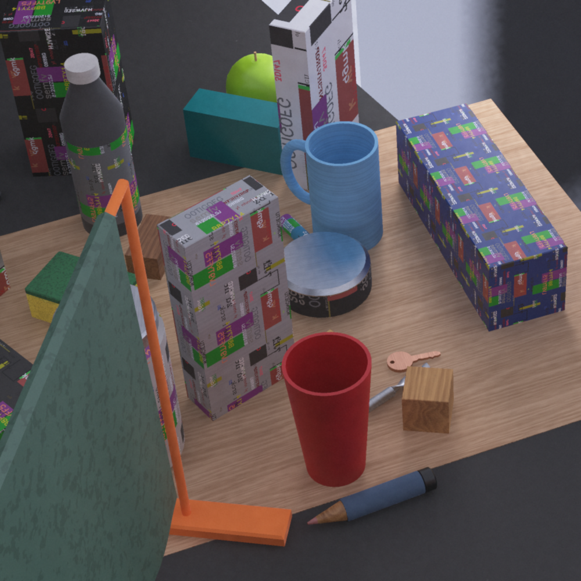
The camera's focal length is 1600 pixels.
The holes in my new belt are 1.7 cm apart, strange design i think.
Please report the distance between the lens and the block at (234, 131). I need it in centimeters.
155 cm
